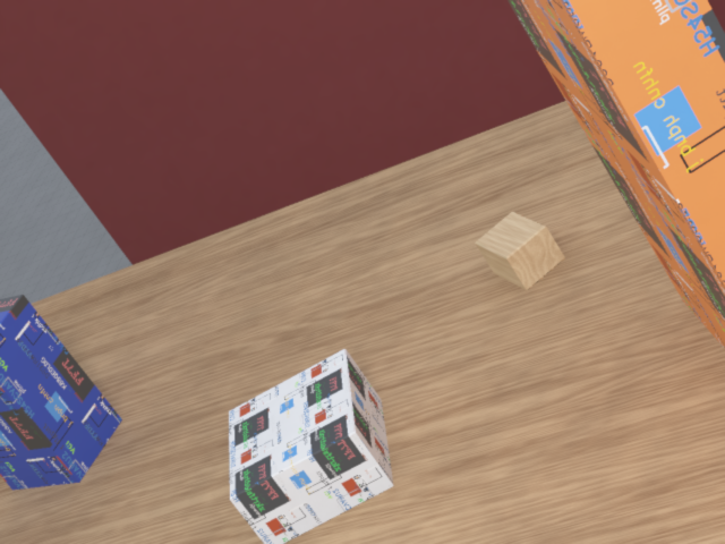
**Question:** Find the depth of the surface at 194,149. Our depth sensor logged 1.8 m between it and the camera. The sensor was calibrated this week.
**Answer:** Depth: 1.8 m.

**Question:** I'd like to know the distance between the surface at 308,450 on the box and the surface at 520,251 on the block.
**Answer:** I get 0.202 m.

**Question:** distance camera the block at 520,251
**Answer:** The depth is 1.22 m.

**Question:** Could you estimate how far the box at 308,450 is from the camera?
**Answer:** The depth is 1.126 m.

